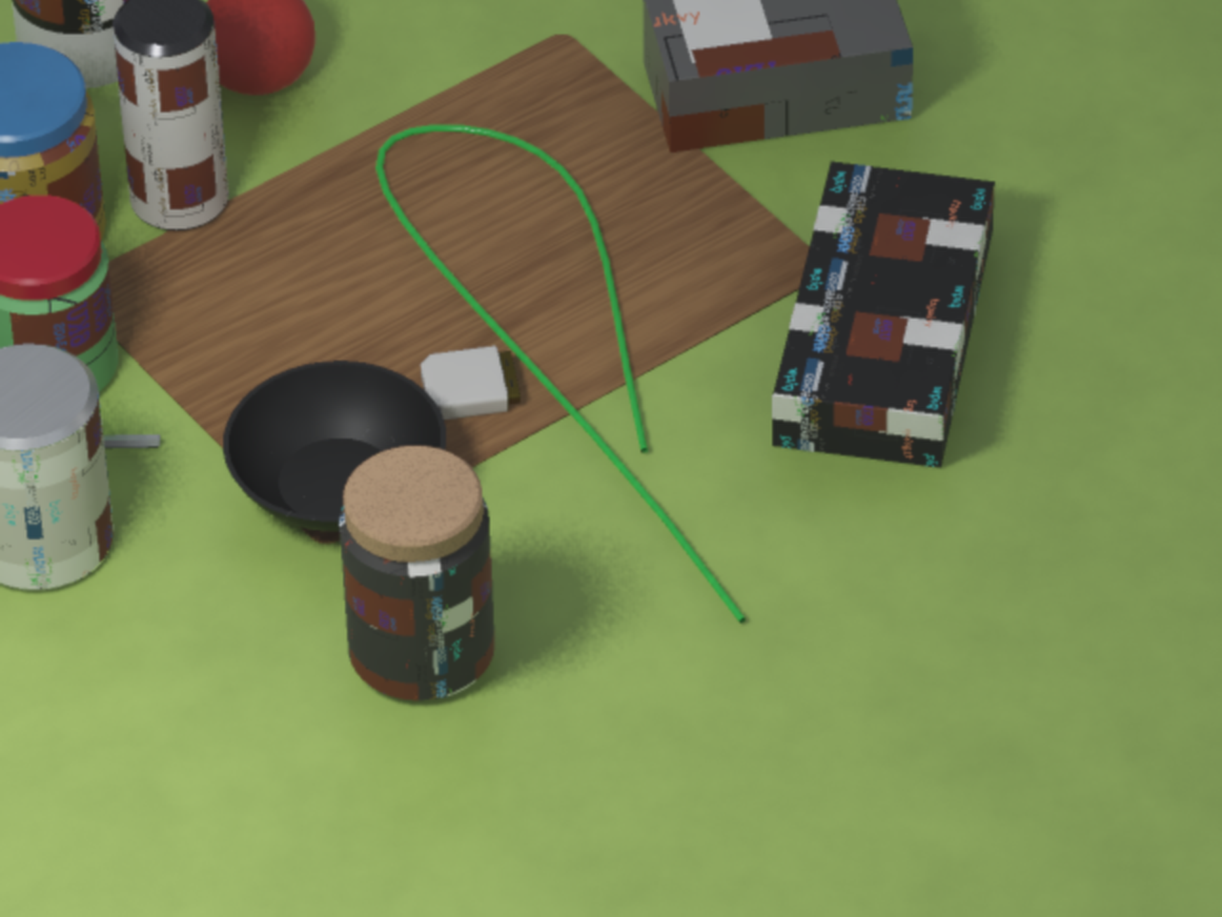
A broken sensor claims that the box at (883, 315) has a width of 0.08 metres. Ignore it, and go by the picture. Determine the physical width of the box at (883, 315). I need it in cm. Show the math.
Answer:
Distance ≈ 309.7 cm
Opposite edges: (798, 295), (969, 332)
Size in the image = √((969 − 798)² + (332 − 295)²) = 175 px
Focal length ≈ 5940 px
Actual size = distance × size in the image / focal length = 309.7 × 175 / 5940 = 9.1 cm
